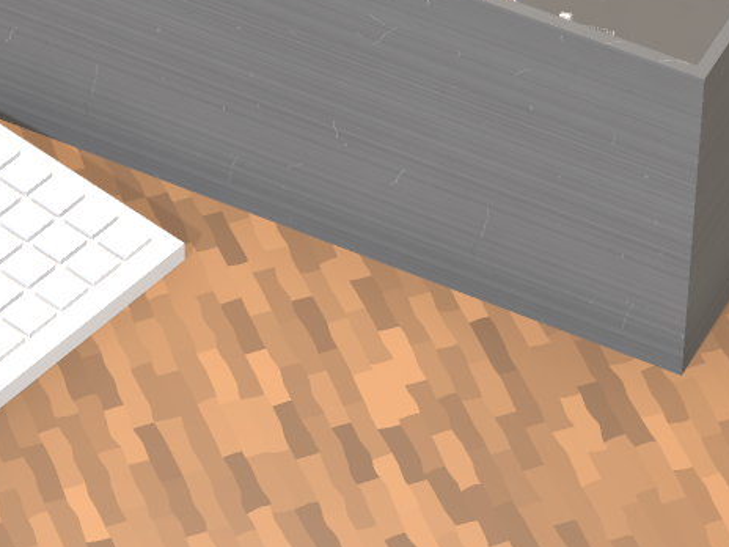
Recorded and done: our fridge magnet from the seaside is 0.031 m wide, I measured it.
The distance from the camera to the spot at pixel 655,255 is 1.9 m.
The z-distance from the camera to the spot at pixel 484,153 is 1.9 m.
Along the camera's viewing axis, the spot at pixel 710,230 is 1.9 m out.
